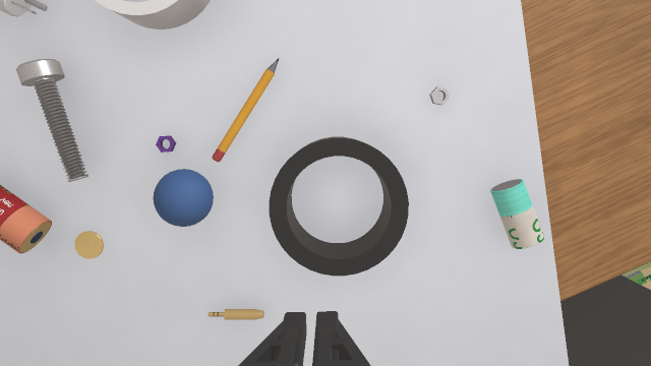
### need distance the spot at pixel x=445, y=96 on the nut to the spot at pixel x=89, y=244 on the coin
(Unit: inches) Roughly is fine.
12

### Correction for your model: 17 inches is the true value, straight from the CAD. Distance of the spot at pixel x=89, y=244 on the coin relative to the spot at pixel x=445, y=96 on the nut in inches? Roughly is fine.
17

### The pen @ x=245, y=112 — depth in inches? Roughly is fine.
20

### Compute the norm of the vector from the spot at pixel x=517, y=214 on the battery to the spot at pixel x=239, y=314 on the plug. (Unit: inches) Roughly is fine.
13

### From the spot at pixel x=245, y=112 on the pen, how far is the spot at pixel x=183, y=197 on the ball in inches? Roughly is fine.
4

